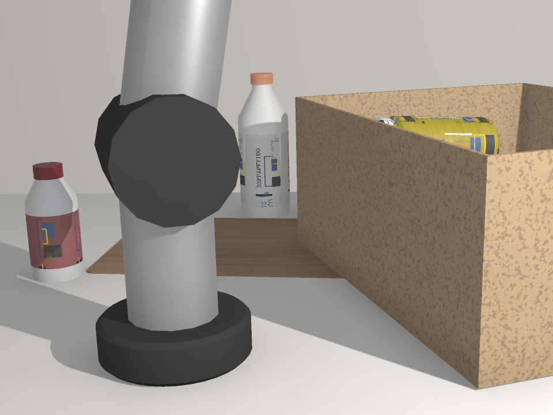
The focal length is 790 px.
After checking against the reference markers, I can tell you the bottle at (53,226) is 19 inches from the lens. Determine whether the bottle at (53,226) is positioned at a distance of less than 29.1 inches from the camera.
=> yes
